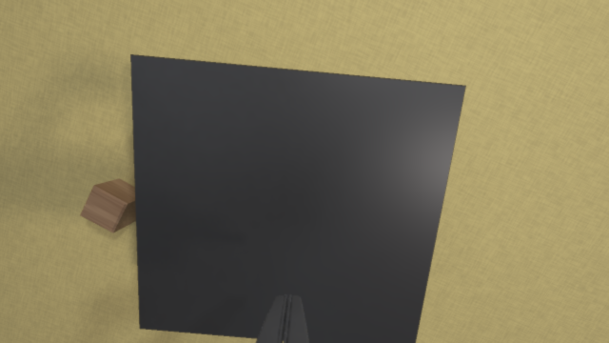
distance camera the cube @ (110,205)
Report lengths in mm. 203 millimeters
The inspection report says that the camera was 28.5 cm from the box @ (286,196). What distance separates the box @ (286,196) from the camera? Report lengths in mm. 285 millimeters
